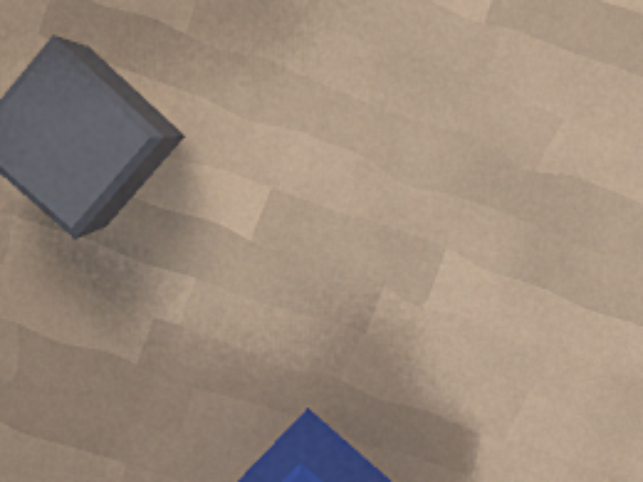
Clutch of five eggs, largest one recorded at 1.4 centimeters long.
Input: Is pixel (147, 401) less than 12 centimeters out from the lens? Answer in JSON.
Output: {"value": false}
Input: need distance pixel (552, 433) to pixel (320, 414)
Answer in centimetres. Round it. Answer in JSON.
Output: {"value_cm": 5}
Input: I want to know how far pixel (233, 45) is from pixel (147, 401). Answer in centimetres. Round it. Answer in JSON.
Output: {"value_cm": 7}
